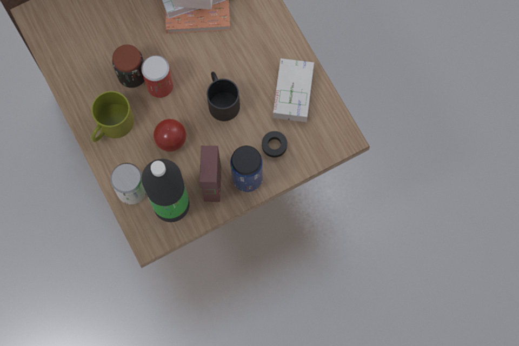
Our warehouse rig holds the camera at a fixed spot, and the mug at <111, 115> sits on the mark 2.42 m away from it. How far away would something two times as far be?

4.84 m

